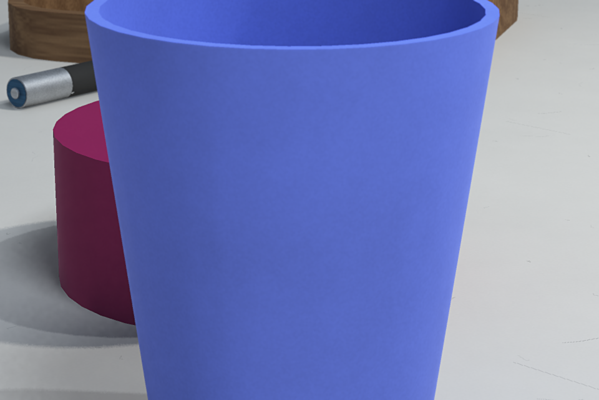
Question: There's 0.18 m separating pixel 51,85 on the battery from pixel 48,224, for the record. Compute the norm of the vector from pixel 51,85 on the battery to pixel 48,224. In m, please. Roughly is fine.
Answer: 0.18 m.

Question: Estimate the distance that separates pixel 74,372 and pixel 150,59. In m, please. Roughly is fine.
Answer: Around 0.14 m.

